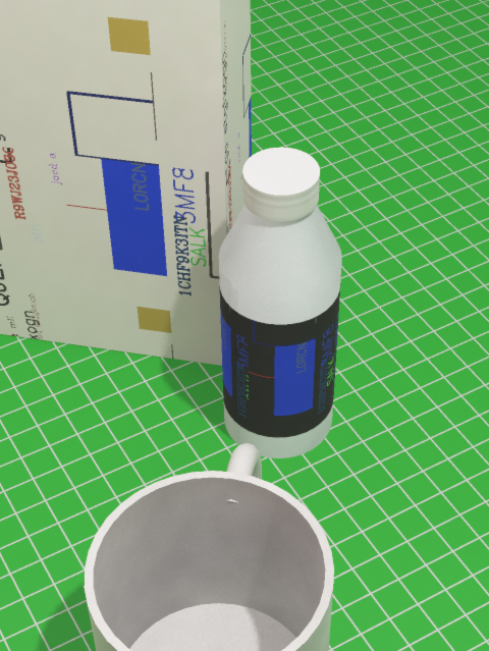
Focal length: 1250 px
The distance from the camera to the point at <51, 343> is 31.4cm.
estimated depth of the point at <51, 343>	31.4cm
